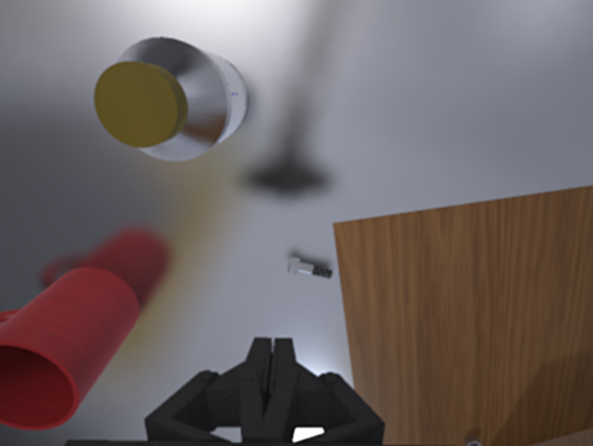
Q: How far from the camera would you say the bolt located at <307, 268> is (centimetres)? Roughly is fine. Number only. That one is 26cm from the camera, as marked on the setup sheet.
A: 26
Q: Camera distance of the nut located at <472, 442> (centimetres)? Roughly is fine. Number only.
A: 33
